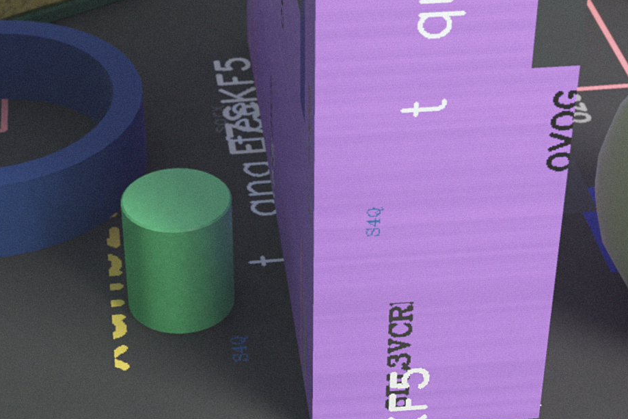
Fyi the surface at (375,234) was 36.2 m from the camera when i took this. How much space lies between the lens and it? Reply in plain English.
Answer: It looks closer to 36.2 centimeters, so I'd double-check that 36.2 m.
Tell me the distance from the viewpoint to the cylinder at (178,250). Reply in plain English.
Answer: 41.1 centimeters from the camera.
